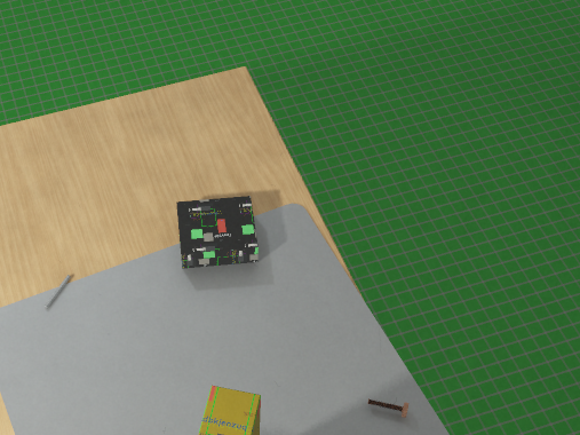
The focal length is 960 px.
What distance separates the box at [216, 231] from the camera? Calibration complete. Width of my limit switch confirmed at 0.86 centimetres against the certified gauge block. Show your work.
Physical size ≈ 7.9 cm
Edge pixels: (180, 235), (254, 228)
Apparent size = √((254 − 180)² + (235 − 228)²) = 74 px
Depth = focal length × physical size ÷ apparent size = 960 × 7.9 ÷ 74 = 102.5 cm
